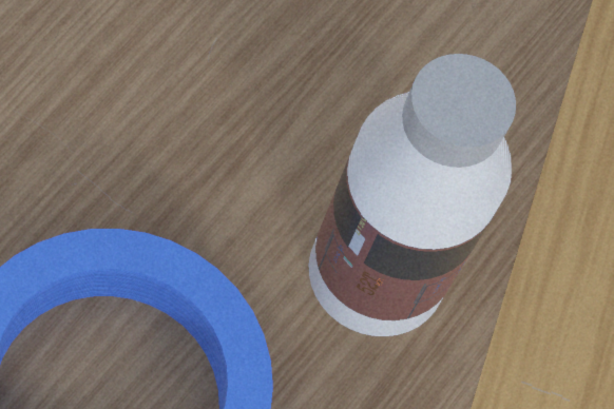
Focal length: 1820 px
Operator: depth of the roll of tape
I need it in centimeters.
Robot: roughly 60.9 cm
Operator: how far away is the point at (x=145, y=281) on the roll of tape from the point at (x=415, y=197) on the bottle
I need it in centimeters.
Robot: roughly 10.8 cm
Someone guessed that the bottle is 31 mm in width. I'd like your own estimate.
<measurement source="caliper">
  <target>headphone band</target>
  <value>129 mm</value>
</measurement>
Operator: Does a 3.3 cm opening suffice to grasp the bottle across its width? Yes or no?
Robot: no
